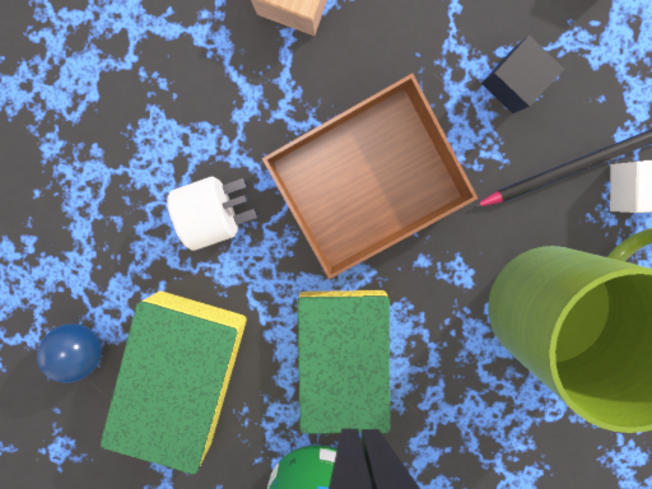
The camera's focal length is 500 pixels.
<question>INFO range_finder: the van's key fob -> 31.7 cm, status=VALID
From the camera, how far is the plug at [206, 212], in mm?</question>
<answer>Relative to the camera, the plug at [206, 212] sits at a depth of 316 mm.</answer>
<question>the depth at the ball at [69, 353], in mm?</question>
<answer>The distance from the camera to the ball at [69, 353] is 331 mm.</answer>
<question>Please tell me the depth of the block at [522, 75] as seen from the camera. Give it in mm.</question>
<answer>The range from the camera to the block at [522, 75] is 314 mm.</answer>
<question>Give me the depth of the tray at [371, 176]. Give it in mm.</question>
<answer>The tray at [371, 176] sits 349 mm from the camera.</answer>
